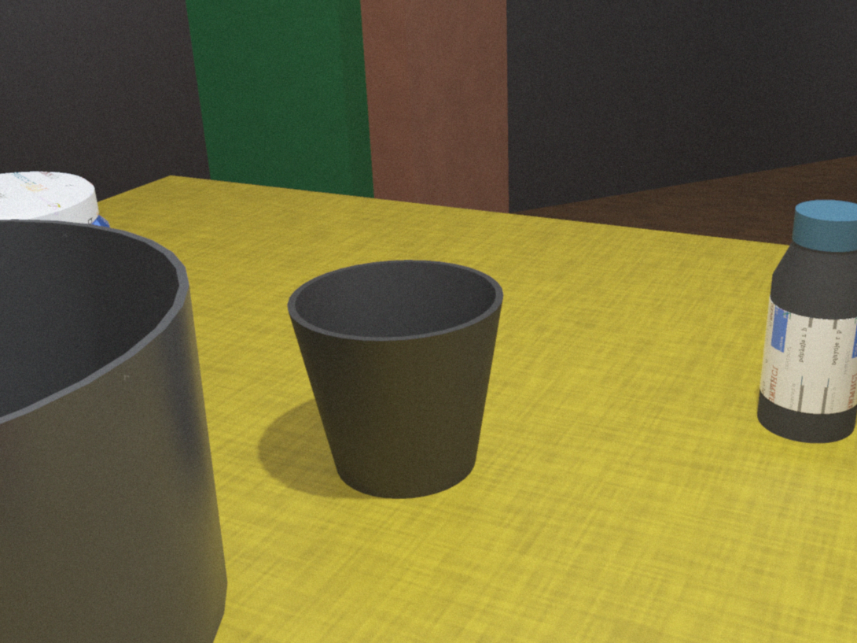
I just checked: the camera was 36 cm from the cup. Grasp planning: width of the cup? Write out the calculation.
Distance from the camera = 36.0 cm (as stated)
Edges: (316, 402), (494, 349)
Size in the image = √((494 - 316)² + (402 - 349)²) = 186 px
Focal length ≈ 990 px
Actual size = distance from the camera · size in the image / focal length = 36.0 · 186 / 990 = 6.8 cm
